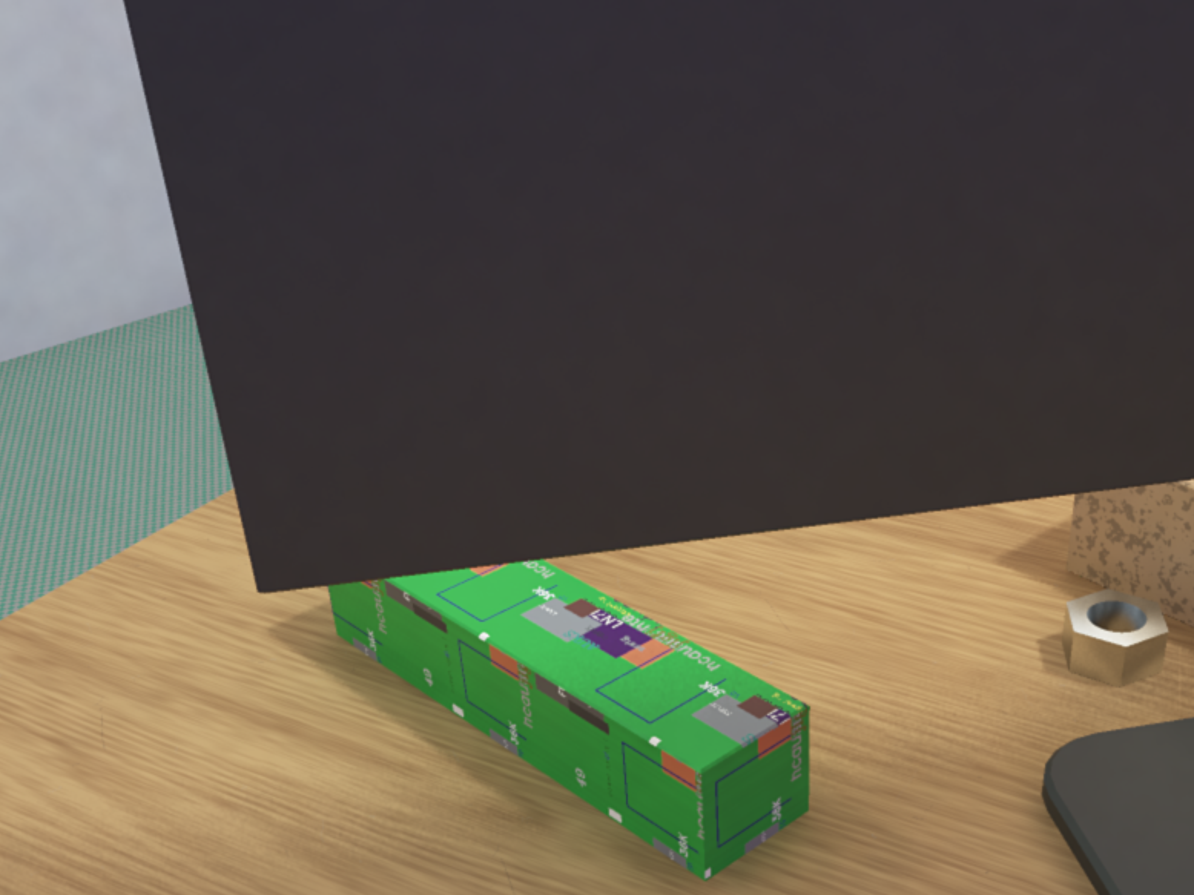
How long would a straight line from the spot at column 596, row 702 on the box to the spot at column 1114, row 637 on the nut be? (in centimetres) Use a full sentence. Taking depth into account, the spot at column 596, row 702 on the box and the spot at column 1114, row 637 on the nut are 18.1 centimetres apart.
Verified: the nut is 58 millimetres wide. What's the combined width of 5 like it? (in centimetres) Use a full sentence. Going by the figure you gave, it's 29 centimetres.
